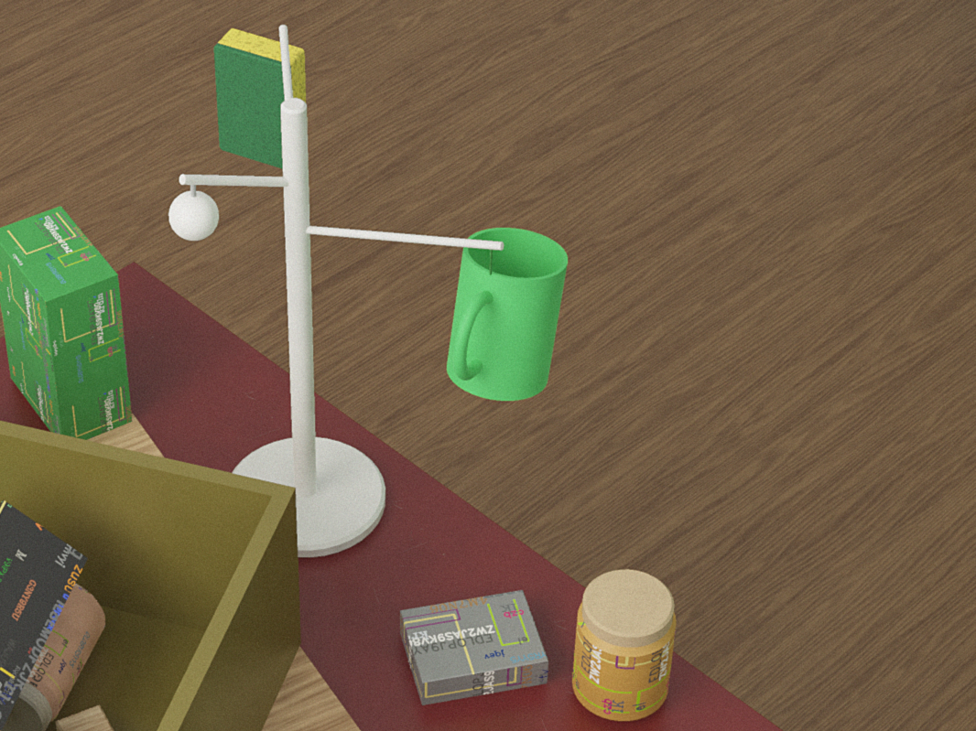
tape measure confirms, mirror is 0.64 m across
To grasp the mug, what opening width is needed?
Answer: About 0.07 m.
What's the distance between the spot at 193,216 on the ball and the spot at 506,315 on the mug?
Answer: About 0.24 m.
